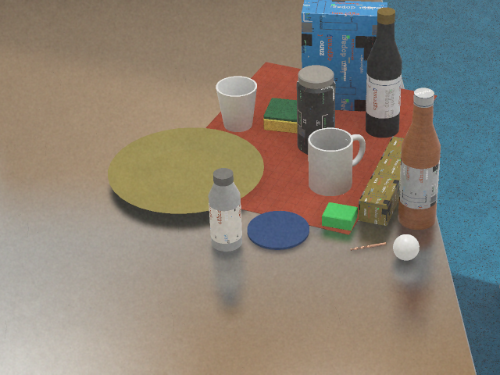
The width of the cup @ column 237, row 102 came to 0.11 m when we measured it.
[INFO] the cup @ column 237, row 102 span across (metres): 0.11
